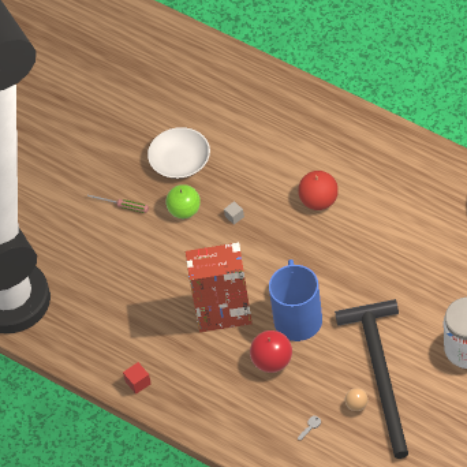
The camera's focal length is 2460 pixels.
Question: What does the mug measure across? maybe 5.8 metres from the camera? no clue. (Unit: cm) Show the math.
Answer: Depth ≈ 424.9 cm
Edge pixels: (272, 303), (318, 297)
Span in the image = √((318 - 272)² + (303 - 297)²) = 46 px
Real span = depth × span in the image / focal length = 424.9 × 46 / 2460 = 7.9 cm
